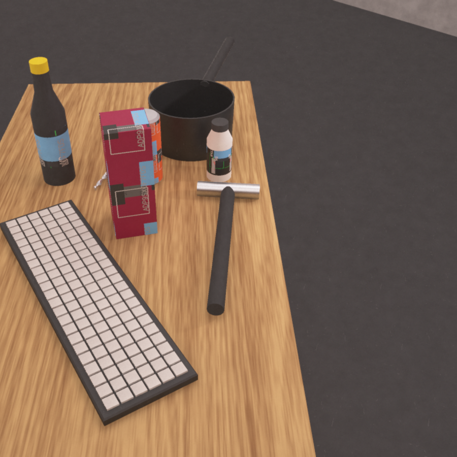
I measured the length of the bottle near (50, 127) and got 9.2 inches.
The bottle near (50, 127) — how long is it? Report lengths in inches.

9.2 inches.

